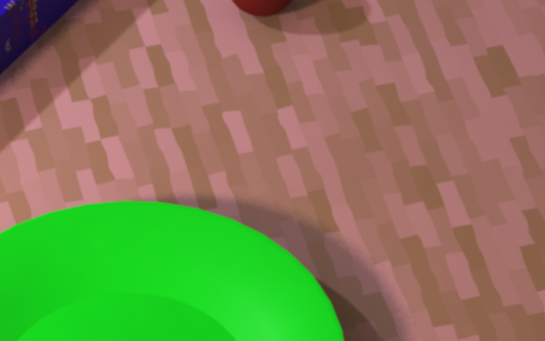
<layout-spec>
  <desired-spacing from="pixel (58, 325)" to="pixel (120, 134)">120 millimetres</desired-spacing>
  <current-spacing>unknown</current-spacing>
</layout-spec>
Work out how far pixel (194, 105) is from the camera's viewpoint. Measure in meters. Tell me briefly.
Approximately 1.74 meters.
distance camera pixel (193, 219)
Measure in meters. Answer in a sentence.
That's 1.65 meters.
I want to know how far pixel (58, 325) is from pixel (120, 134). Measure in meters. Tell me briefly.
~0.15 meters
